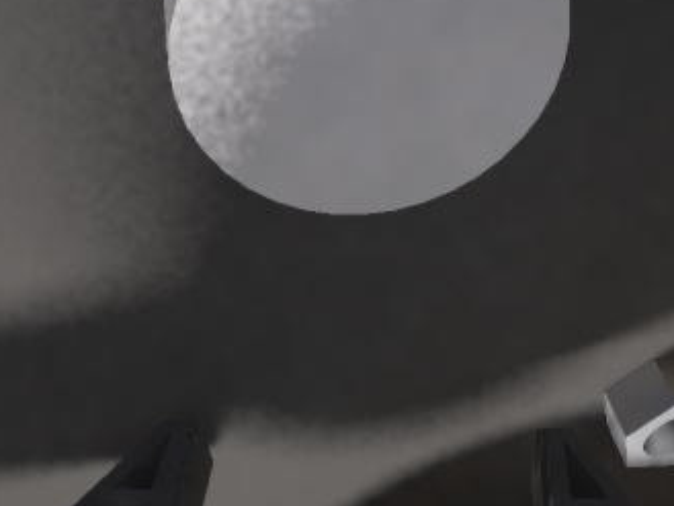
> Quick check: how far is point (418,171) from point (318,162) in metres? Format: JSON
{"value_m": 0.009}
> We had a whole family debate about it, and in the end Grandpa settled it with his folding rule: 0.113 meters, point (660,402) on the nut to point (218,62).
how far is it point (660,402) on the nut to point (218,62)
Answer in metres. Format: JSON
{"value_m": 0.113}
